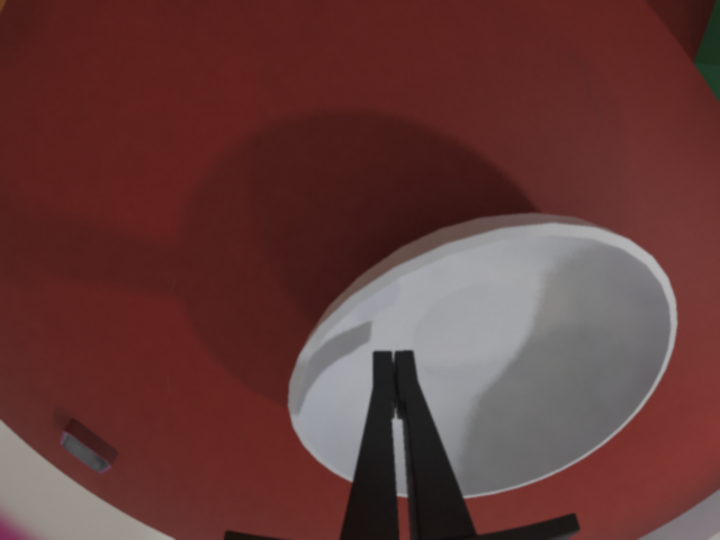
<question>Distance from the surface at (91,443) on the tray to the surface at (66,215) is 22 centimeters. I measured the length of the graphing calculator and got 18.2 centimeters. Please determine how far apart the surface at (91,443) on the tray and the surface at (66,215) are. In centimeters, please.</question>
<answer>22 centimeters</answer>
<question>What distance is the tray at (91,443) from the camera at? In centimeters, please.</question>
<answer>19.7 centimeters</answer>
